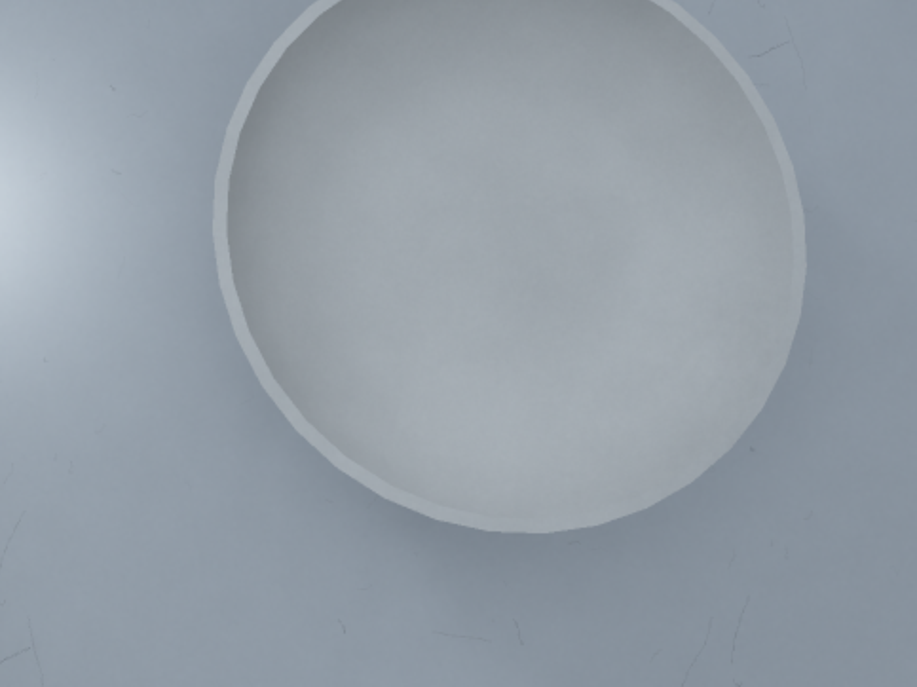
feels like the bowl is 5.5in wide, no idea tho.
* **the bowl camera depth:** 13.8in
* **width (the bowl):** 5.2in
